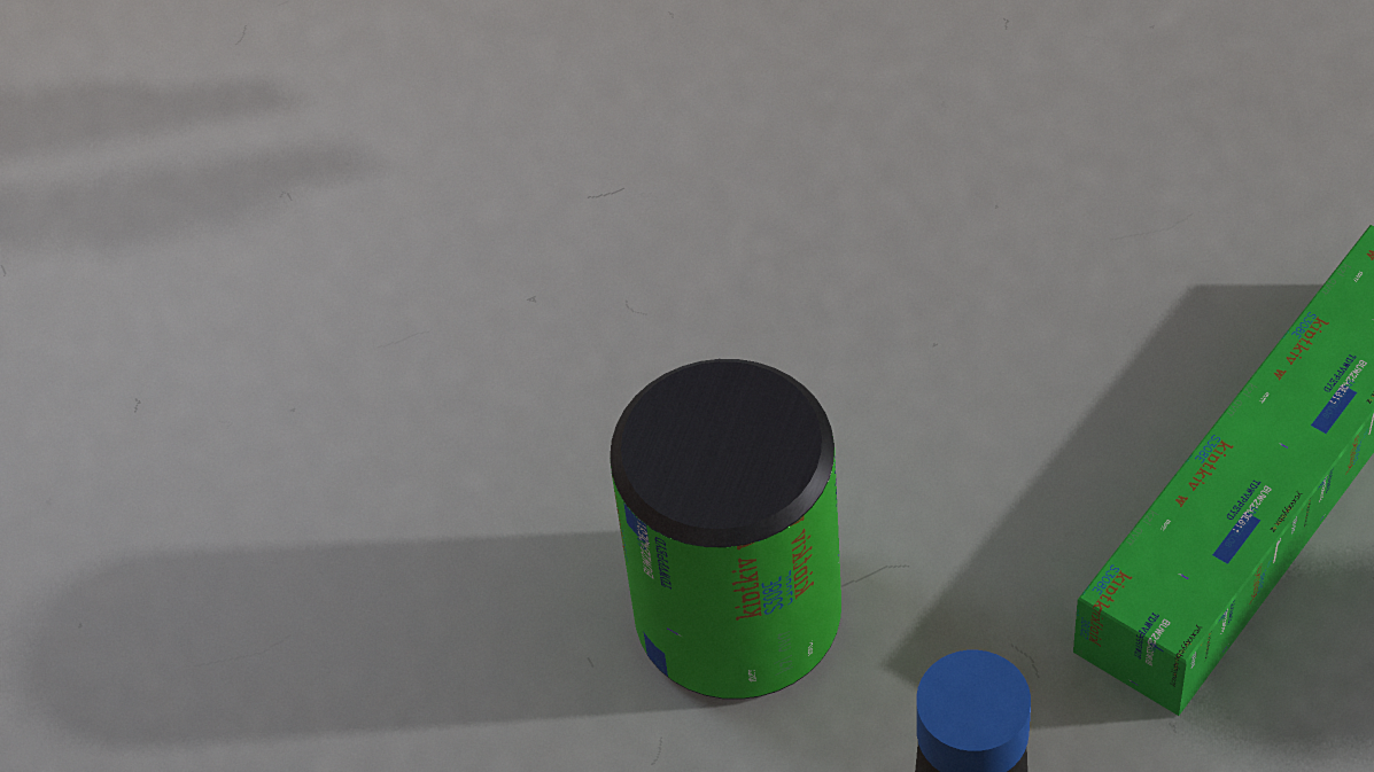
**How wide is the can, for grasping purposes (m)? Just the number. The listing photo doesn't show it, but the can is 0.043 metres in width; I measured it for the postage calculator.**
0.043

